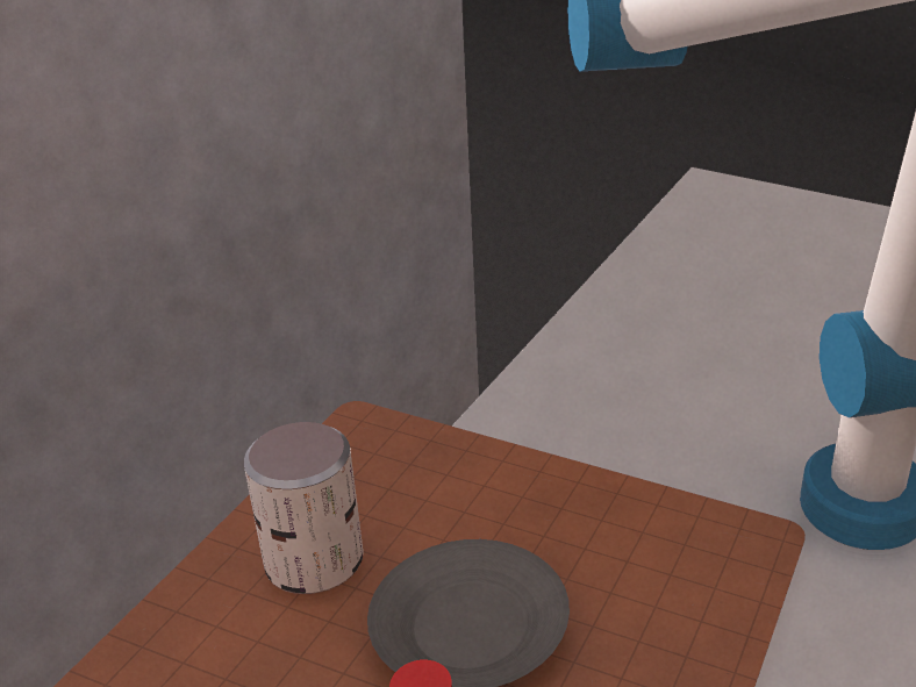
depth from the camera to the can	75.2 centimeters
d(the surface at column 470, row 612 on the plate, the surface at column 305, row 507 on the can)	14.2 centimeters
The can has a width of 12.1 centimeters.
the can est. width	12.1 centimeters
